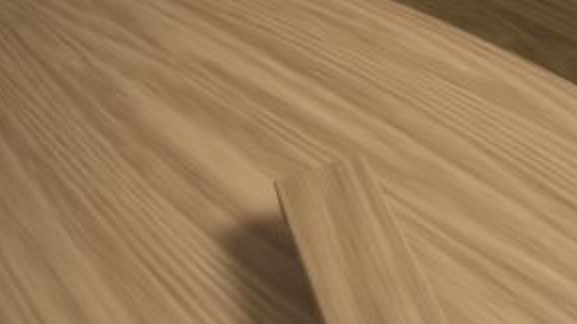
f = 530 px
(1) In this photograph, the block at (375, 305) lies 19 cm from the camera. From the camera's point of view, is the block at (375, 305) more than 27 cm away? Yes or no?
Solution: No.
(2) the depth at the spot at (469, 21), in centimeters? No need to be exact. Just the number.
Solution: 73
